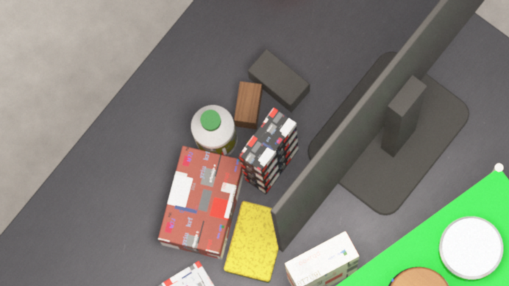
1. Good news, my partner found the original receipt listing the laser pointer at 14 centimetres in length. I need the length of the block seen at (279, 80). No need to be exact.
Estimated 9 centimetres.
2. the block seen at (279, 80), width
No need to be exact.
Looks like 5 centimetres.
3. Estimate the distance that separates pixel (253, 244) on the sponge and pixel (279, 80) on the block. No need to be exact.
Just about 25 centimetres.
